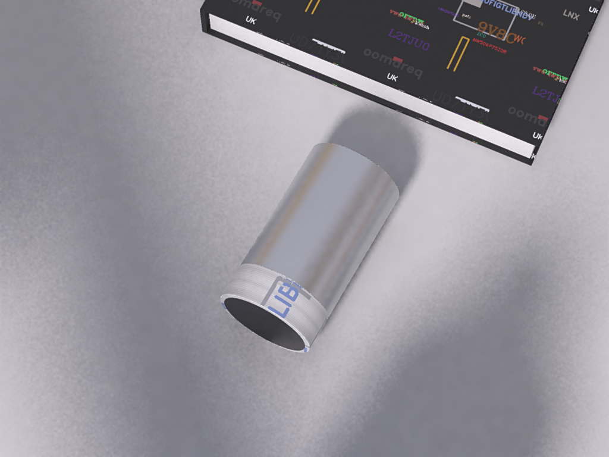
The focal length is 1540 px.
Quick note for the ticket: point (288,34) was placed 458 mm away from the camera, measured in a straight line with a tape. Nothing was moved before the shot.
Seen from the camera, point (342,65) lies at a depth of 454 mm.
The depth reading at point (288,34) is 458 mm.
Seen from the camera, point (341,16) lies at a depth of 460 mm.
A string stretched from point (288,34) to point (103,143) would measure 64 mm.
